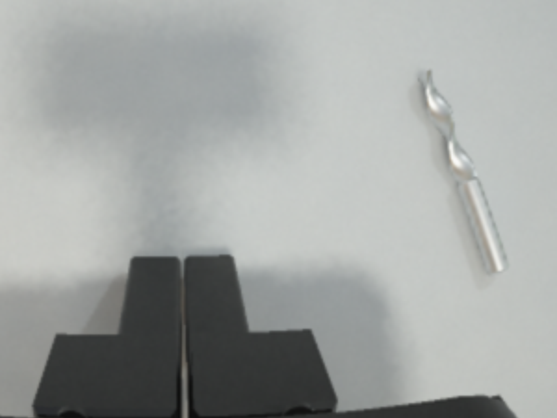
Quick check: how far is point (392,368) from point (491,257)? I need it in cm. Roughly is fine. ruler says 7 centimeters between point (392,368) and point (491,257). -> 7 centimeters
